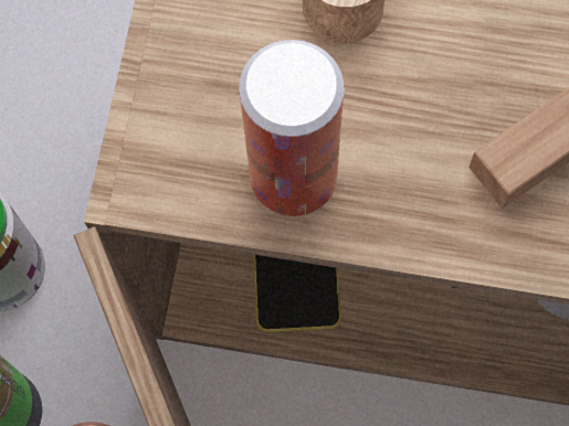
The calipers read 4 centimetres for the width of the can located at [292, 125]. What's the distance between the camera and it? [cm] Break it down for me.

True size ≈ 4.0 cm (your figure)
Endpoints: (244, 128), (340, 128)
Size in the image = 340 − 244 = 96 px
Focal length ≈ 1190 px
Depth = focal length × true size ÷ size in the image = 1190 × 4.0 ÷ 96 = 49.6 cm
